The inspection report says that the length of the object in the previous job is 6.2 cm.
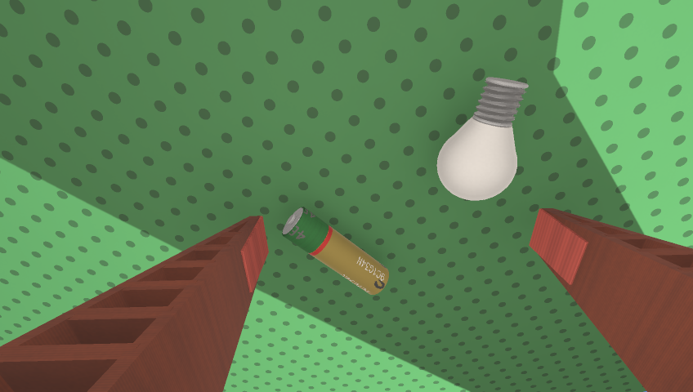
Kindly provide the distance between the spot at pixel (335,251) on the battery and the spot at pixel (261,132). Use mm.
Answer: 54
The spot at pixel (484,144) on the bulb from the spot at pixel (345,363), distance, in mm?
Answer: 160
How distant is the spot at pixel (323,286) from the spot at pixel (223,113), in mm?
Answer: 92
